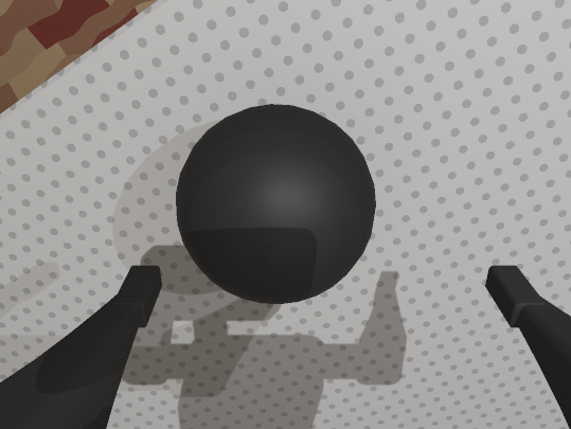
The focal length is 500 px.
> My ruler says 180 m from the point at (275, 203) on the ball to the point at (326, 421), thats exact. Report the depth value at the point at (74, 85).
183 mm
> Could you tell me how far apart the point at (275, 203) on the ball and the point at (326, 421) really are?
About 176 mm, going by the photo. Is 180 m a typo?
